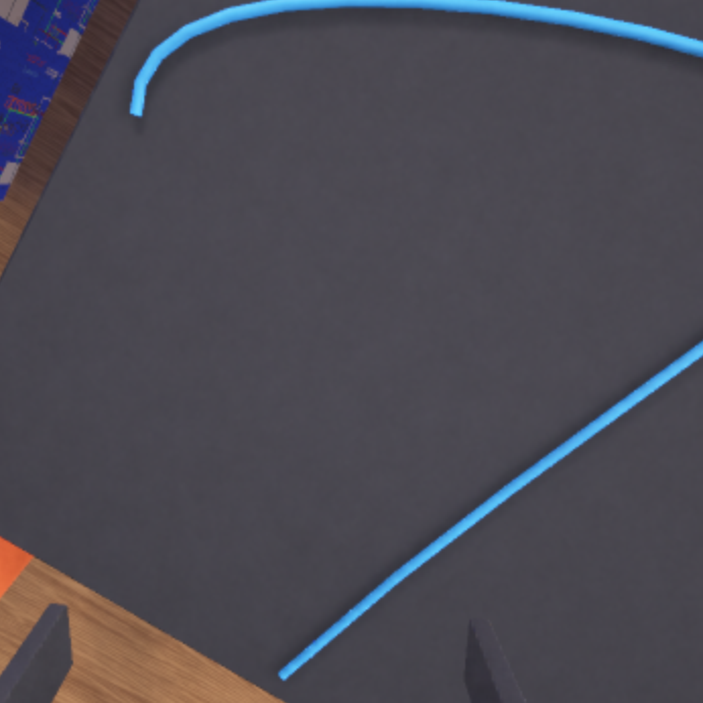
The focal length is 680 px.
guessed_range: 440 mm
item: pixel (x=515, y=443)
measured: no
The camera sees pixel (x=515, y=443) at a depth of 341 mm.
